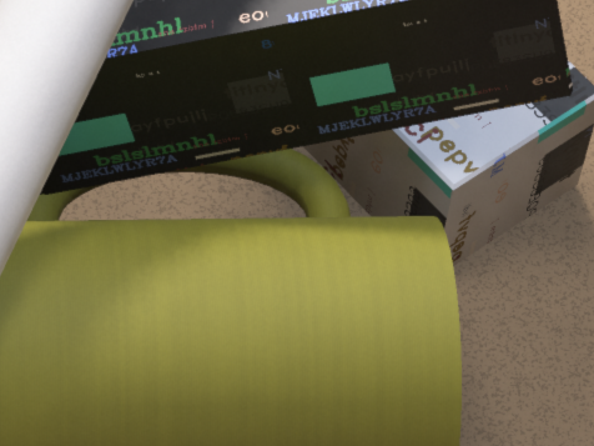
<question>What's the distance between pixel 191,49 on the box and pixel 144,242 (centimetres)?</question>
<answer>Straight-line distance, pixel 191,49 on the box to pixel 144,242: 4.2 cm.</answer>
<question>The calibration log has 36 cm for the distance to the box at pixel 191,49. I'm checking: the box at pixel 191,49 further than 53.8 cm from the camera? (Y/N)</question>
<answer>N.</answer>
